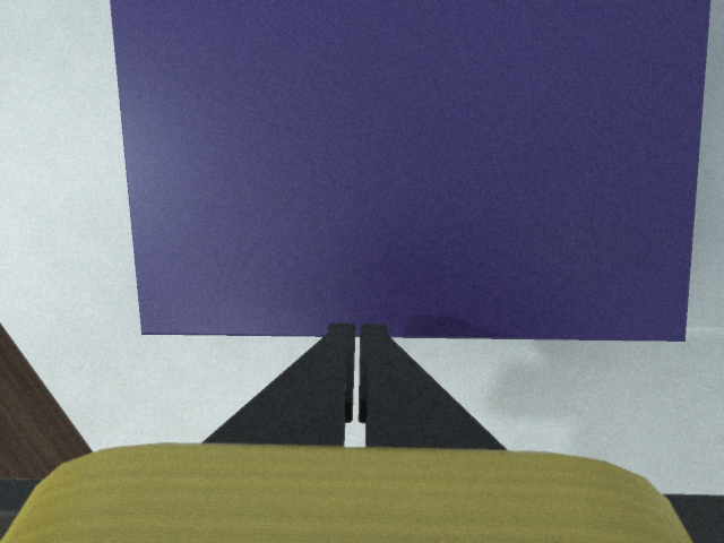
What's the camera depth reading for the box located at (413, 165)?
Depth: 5.1 inches.

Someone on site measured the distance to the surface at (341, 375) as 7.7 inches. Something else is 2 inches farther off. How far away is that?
Going by the figure you gave, it's 9.7 inches.

